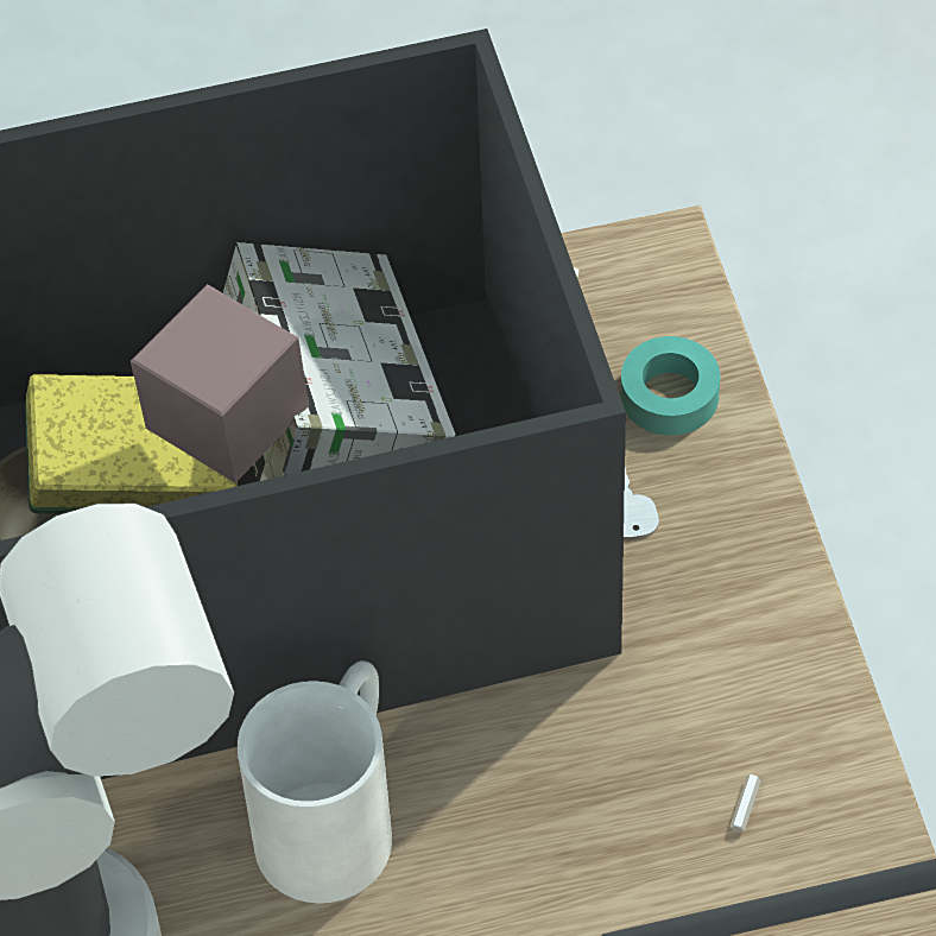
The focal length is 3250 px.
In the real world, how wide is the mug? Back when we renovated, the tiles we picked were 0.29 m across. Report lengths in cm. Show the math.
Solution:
Distance ≈ 159.4 cm
Endpoints: (243, 790), (385, 778)
Size in pixels = √((385 − 243)² + (790 − 778)²) = 143 px
Physical size = distance × size in pixels ÷ focal length = 159.4 × 143 ÷ 3250 = 7.0 cm
